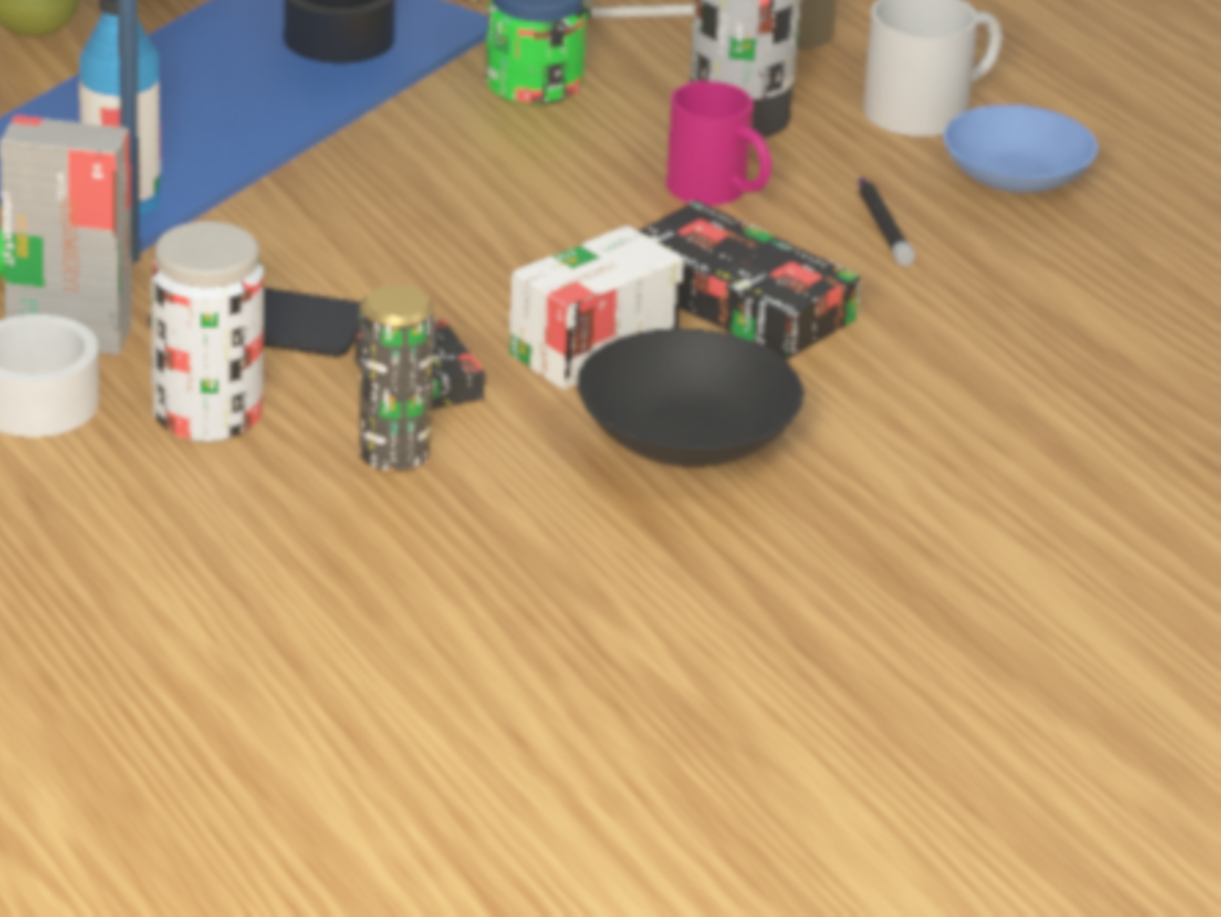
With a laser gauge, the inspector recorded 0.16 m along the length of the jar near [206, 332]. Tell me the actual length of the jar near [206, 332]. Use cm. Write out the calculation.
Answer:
True size ≈ 16.0 cm (from the question)
There's nothing to calculate: the length is 16.0 cm.
